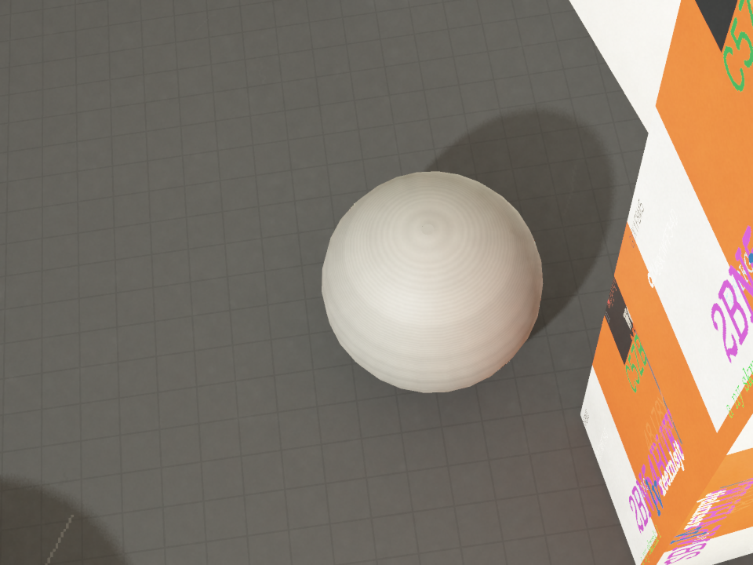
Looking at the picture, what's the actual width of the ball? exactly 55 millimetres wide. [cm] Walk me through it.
True size = 5.5 cm (as stated)
So the width is 5.5 cm.
